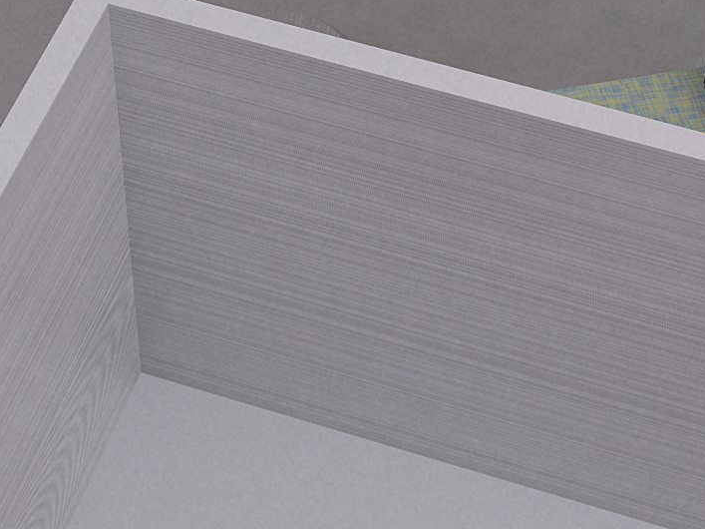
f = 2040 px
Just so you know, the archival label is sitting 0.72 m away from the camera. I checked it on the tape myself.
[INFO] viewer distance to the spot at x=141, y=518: 0.801 m
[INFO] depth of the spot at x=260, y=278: 0.763 m
